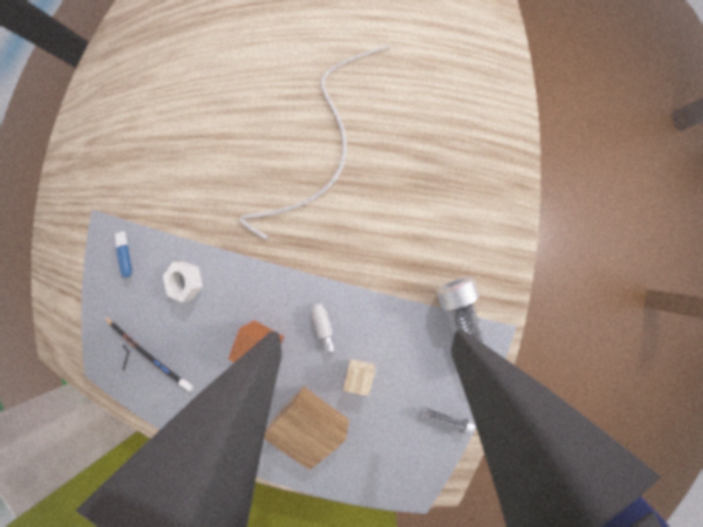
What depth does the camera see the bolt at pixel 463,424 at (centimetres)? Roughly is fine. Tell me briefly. Close to 21 centimetres.
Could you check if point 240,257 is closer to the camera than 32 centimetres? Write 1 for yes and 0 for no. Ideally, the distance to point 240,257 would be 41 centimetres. 1
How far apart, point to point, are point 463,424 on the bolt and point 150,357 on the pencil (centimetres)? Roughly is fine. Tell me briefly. They're about 32 centimetres apart.
